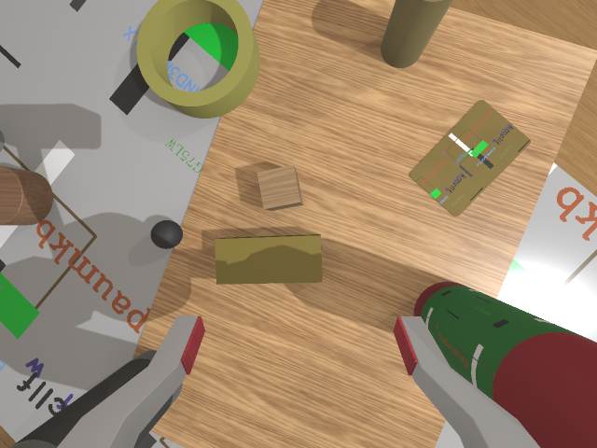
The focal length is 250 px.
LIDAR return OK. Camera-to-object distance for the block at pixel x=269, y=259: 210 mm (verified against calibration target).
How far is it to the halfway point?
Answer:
105 mm
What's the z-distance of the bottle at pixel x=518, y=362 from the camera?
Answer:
112 mm
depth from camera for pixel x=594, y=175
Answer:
1061 mm
